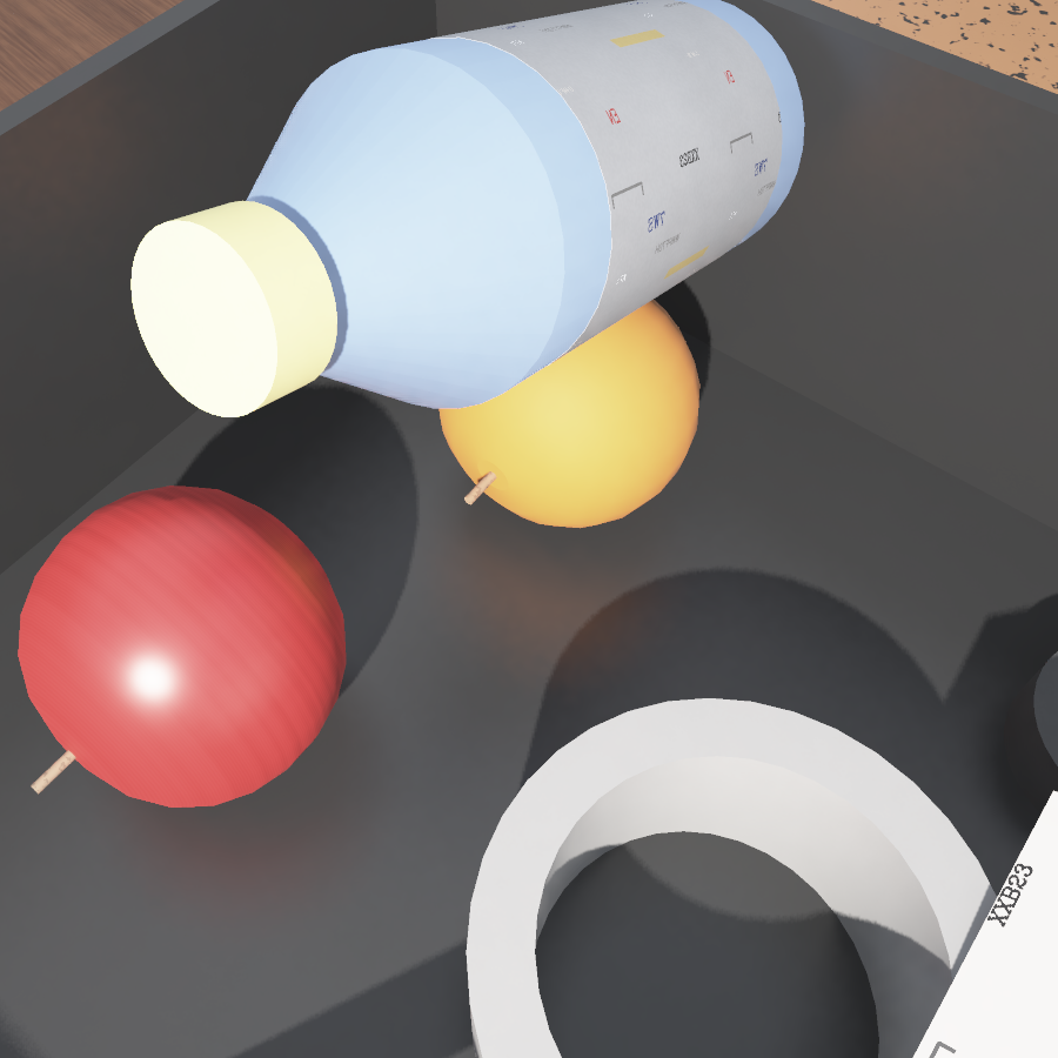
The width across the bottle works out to 61 mm.
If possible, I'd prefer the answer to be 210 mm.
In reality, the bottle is 61 mm wide.
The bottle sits 175 mm from the camera.
